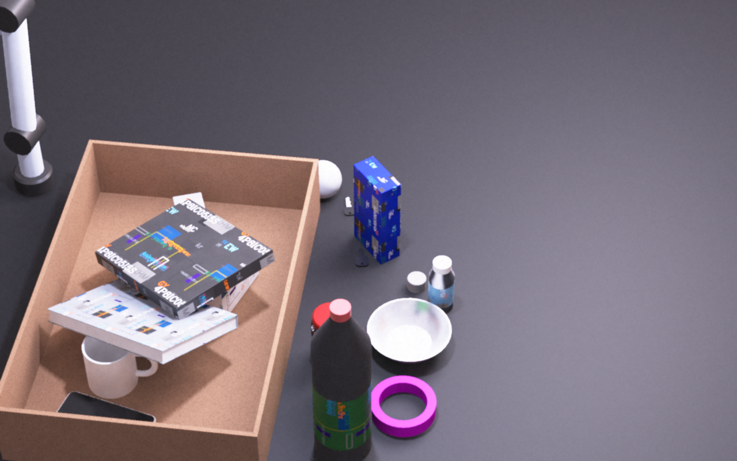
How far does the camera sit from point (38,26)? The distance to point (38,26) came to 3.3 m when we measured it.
3.3 m

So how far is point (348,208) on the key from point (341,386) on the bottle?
Approximately 0.59 m

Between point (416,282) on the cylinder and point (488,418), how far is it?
Approximately 0.29 m

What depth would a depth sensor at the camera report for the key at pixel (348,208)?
Approximately 2.93 m

